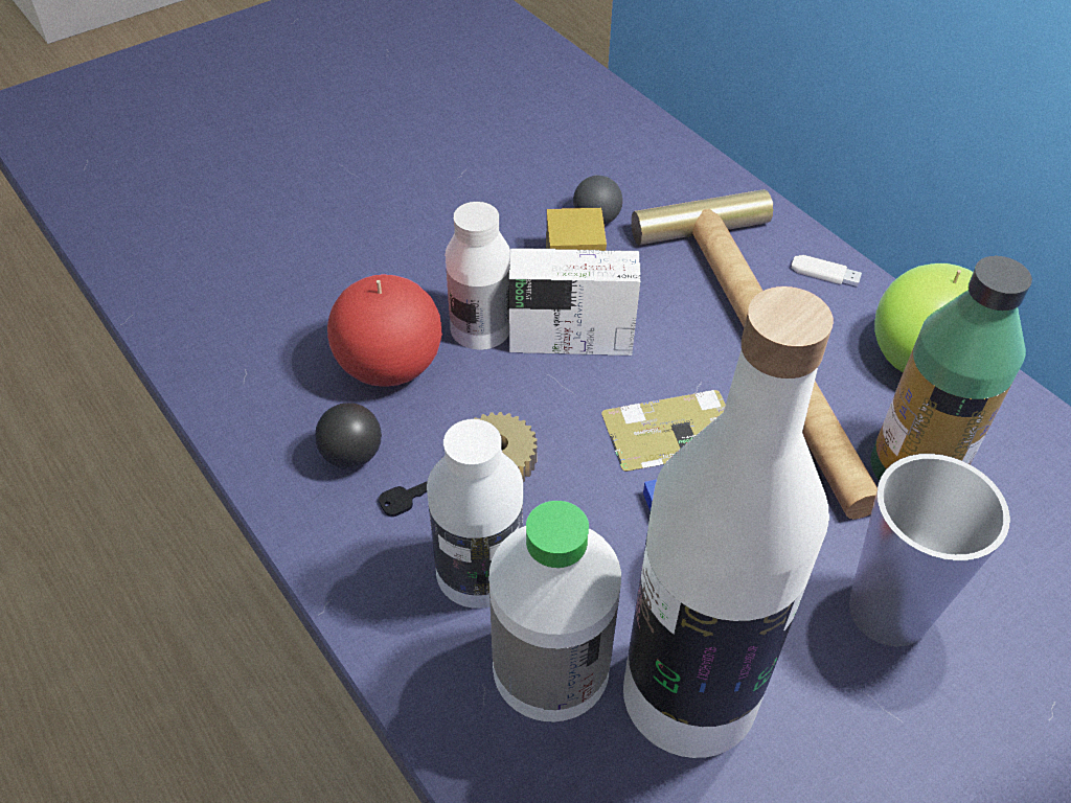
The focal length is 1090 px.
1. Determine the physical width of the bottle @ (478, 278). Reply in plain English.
Around 42 mm across.
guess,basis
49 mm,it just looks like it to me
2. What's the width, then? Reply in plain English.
42 mm wide.
